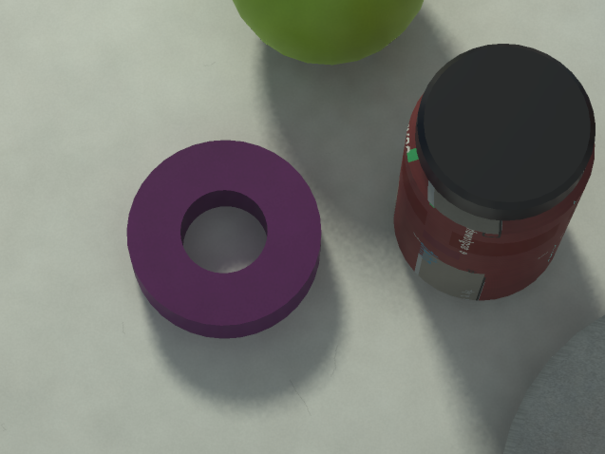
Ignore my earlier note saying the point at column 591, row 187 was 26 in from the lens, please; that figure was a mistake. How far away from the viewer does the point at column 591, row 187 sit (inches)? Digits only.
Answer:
28.3
